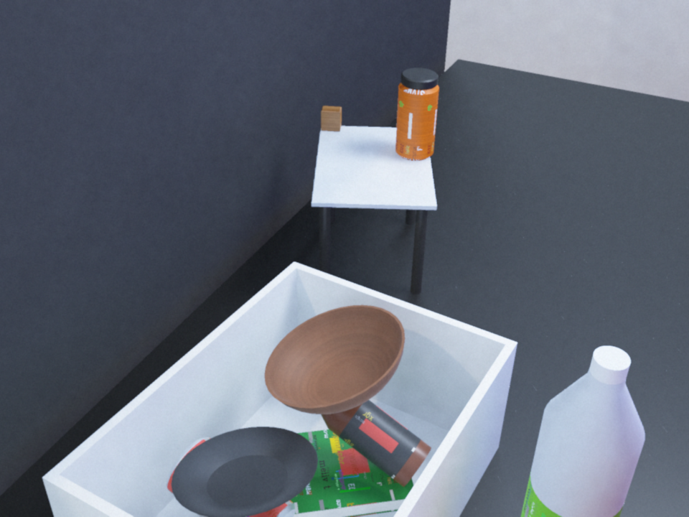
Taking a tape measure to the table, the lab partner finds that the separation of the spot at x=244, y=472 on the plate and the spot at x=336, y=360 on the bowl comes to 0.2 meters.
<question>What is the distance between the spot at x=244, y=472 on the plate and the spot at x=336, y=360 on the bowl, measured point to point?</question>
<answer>0.2 meters</answer>
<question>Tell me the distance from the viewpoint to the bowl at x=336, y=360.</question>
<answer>0.996 meters</answer>
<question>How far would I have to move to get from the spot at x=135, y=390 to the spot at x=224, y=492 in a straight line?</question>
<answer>0.374 meters</answer>
